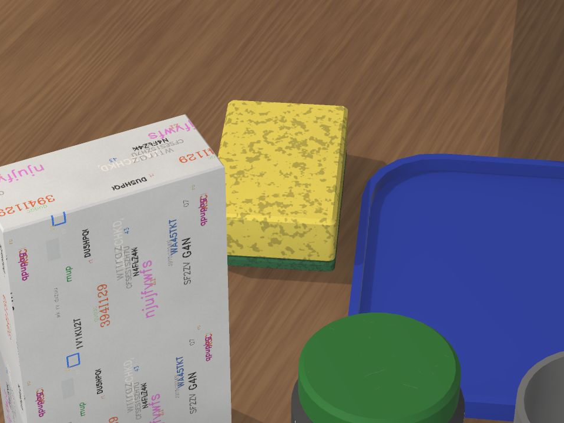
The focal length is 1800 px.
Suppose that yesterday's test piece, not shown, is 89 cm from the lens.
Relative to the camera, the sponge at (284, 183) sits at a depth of 90.7 cm.
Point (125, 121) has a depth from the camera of 100.4 cm.
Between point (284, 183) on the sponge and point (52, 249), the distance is 23.2 cm.
